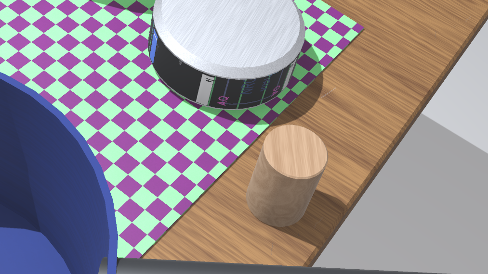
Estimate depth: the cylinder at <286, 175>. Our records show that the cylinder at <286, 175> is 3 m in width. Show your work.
3 m can't be right, so I'll go by the picture.
Physical size ~ 3.0 cm
Edge pixels: (257, 162), (315, 189)
Size in pixels = sqrt((315 - 257)**2 + (189 - 162)**2) = 64 px
Focal length ~ 870 px
Depth = focal length * physical size / size in pixels = 870 * 3.0 / 64 = 40.8 cm
